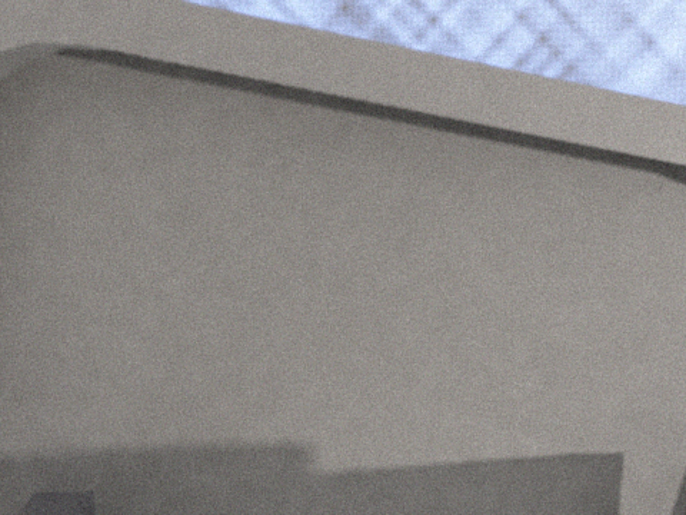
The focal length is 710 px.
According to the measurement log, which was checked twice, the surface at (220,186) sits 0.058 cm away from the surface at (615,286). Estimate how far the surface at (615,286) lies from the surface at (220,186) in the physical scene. 0.058 cm can't be right. It looks like about 0.058 metres.
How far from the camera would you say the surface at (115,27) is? roughly 0.079 metres
